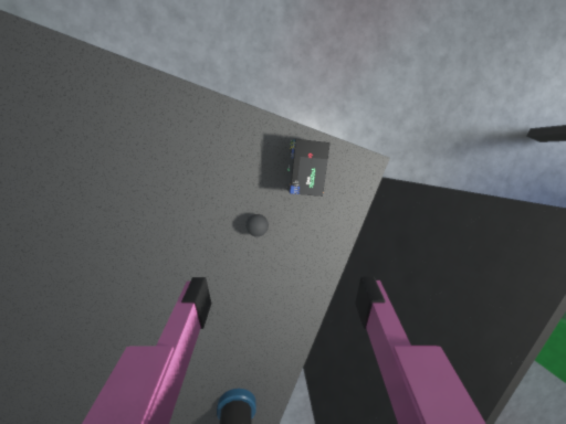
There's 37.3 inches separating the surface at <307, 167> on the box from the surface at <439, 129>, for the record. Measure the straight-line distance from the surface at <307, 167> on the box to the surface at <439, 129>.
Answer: 37.3 inches
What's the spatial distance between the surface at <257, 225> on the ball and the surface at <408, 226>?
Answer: Roughly 19.3 inches
